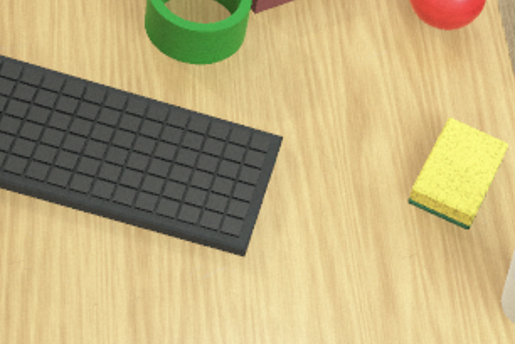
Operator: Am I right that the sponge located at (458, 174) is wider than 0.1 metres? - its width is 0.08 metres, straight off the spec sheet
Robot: No
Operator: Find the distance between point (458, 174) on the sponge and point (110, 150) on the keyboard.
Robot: ~0.4 metres
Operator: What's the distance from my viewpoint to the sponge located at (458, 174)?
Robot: ~1.91 metres
